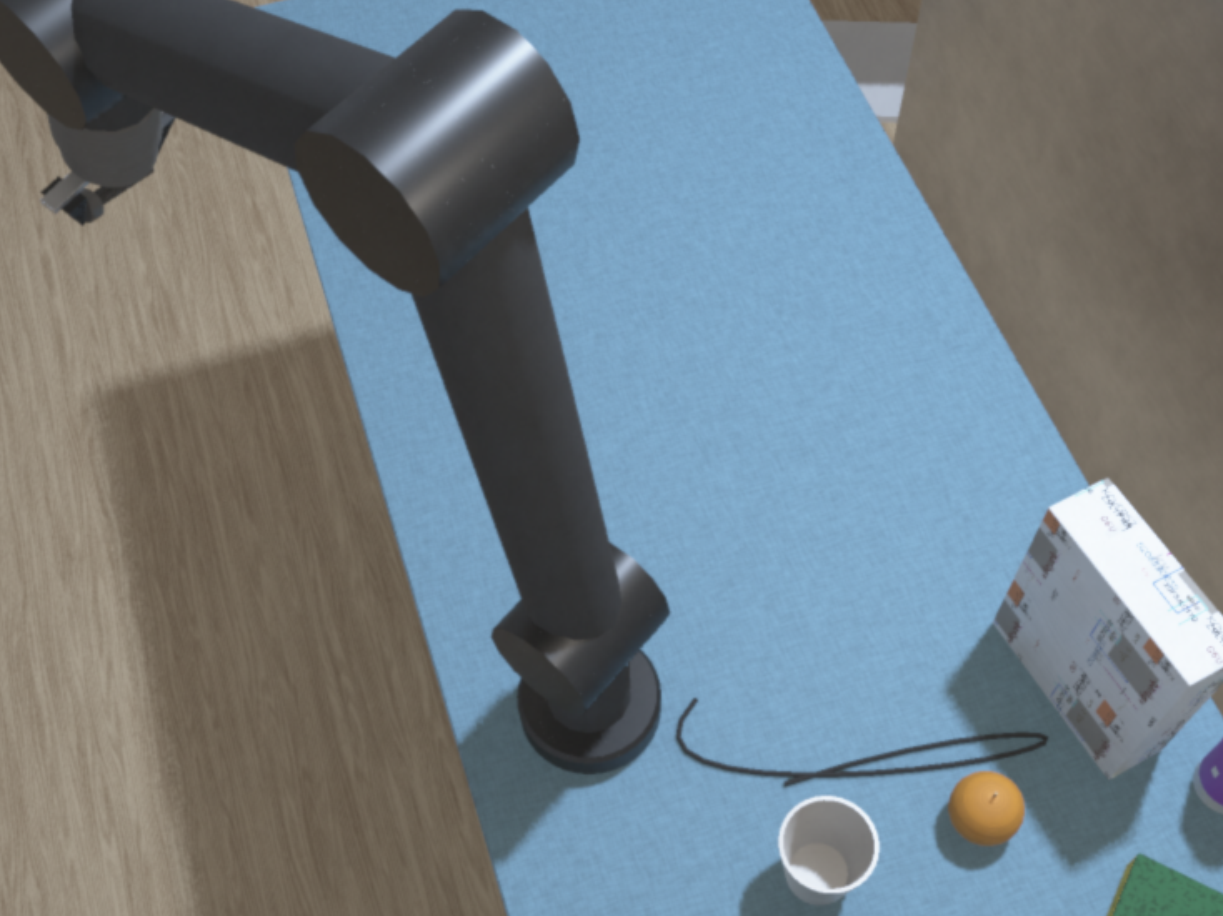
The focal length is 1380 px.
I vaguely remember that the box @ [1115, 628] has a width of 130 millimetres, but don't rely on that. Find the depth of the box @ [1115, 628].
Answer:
1048 millimetres
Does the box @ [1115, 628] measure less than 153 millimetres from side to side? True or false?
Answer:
false
